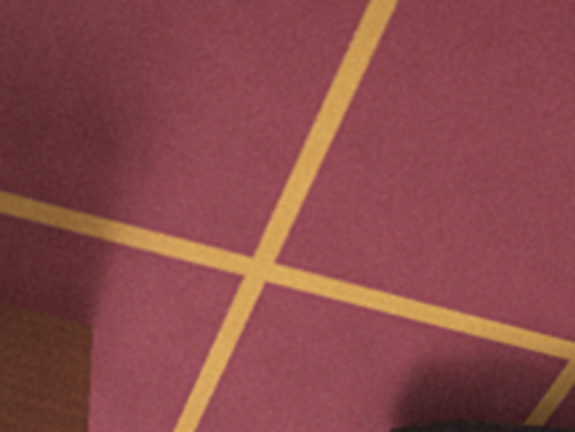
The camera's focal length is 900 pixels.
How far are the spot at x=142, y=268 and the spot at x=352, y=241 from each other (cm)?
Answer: 2.2 centimeters
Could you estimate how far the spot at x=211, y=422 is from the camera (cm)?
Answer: 10.3 centimeters
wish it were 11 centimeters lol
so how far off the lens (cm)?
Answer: 10.3 centimeters
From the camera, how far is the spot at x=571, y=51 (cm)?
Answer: 8.6 centimeters
